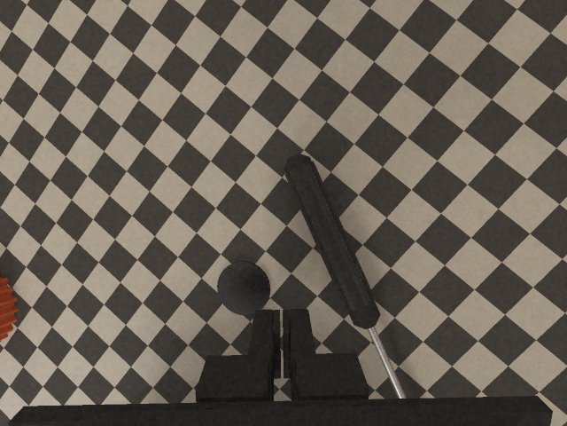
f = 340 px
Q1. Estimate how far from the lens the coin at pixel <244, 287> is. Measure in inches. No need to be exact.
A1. ~6 inches

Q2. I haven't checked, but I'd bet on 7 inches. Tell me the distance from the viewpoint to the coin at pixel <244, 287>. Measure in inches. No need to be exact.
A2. ~6 inches

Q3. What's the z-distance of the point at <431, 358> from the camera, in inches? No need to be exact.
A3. ~6 inches

